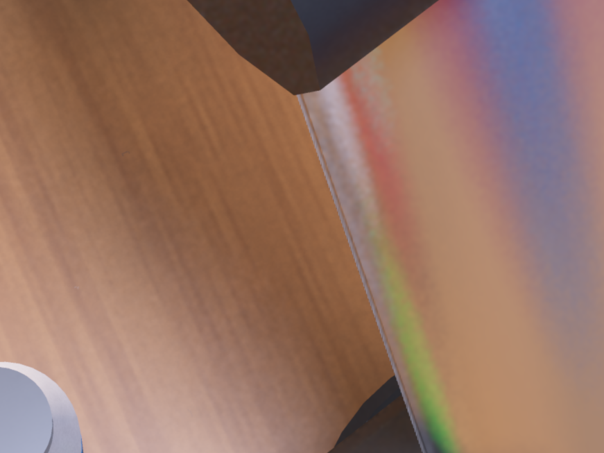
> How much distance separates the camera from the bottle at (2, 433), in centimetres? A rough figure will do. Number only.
89
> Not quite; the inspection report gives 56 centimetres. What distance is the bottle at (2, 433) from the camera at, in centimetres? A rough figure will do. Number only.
56
